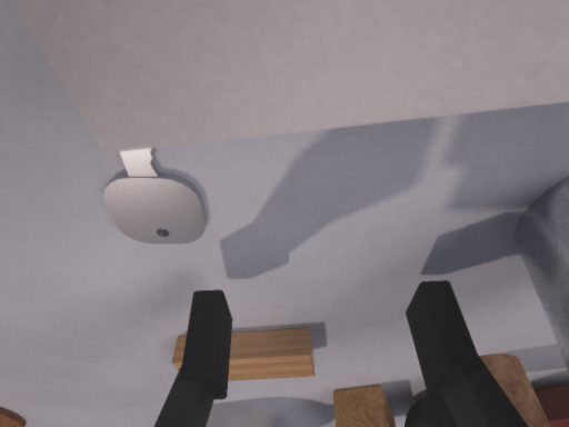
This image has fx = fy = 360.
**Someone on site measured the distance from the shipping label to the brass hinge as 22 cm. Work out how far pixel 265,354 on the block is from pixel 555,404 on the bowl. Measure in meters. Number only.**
0.167

